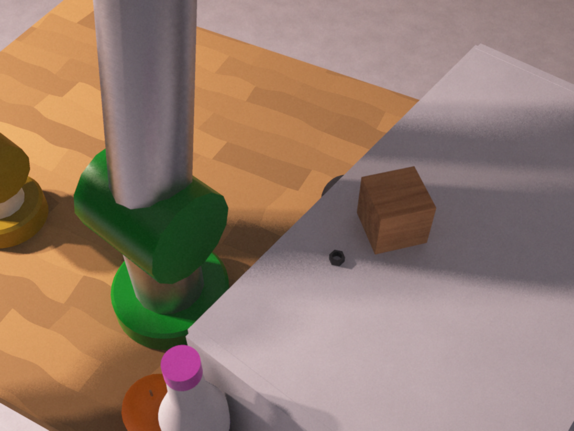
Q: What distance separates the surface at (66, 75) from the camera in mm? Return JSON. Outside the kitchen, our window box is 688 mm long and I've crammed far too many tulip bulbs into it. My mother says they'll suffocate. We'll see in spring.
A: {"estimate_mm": 1076}
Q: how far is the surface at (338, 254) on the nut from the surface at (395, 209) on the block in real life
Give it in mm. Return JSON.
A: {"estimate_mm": 69}
